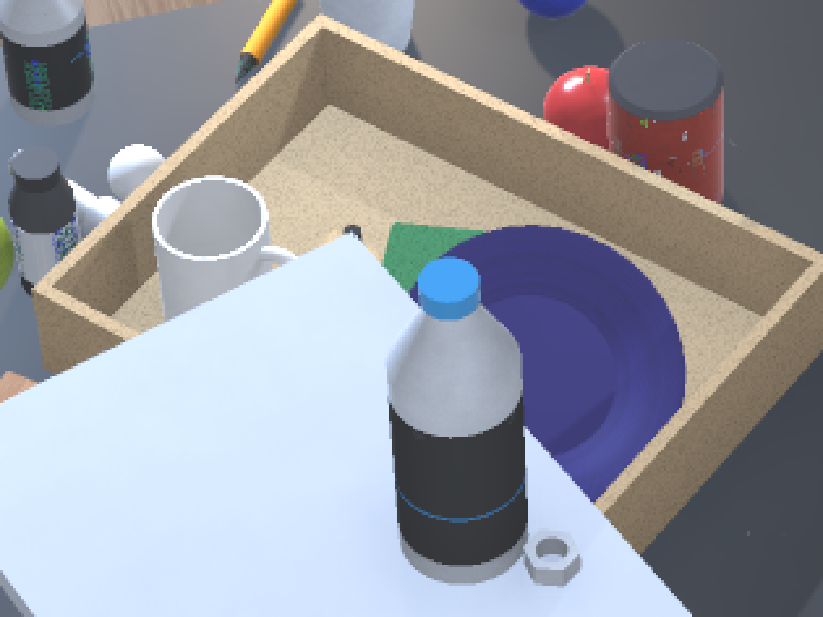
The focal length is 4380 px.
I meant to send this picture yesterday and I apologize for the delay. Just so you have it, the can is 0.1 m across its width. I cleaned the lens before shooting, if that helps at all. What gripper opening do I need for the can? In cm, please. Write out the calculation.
Physical size = 10.0 cm (given)
No estimate is needed, so the answer is 10.0 cm.
